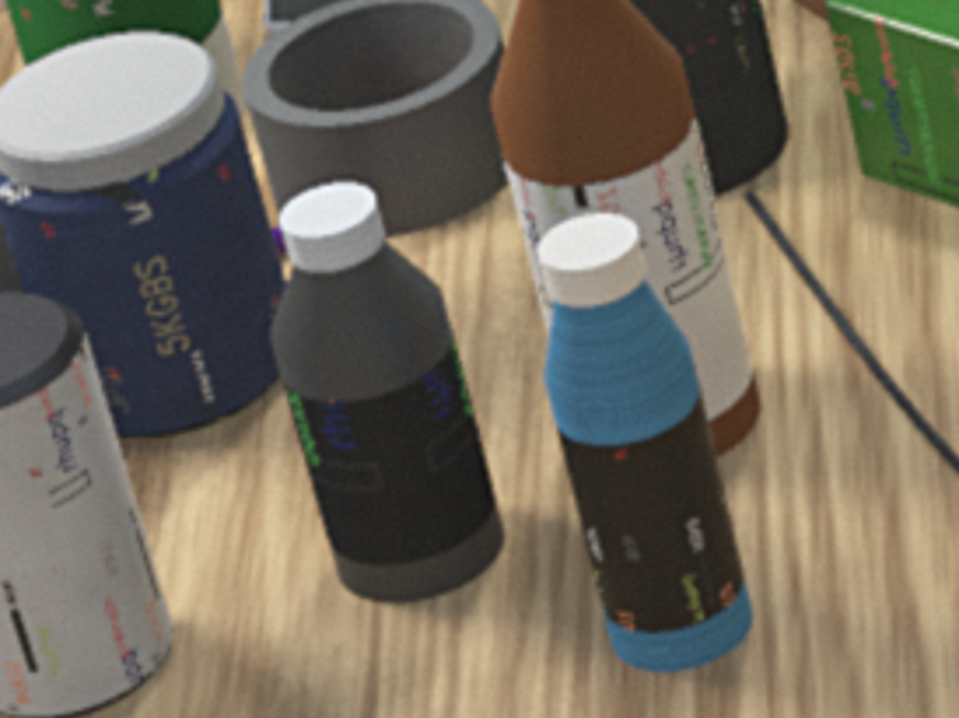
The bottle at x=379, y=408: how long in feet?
0.4 ft
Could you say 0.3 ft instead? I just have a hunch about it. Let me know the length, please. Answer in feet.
0.4 ft
